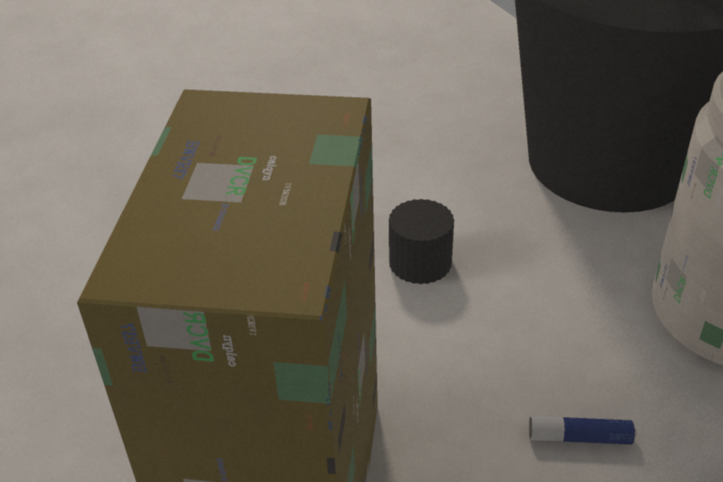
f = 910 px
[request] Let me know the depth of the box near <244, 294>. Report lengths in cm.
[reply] Close to 23.5 centimeters.
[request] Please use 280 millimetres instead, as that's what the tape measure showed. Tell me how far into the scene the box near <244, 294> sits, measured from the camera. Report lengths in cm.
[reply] It's 28 centimeters away.
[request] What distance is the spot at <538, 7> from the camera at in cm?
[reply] That's 53.1 centimeters.
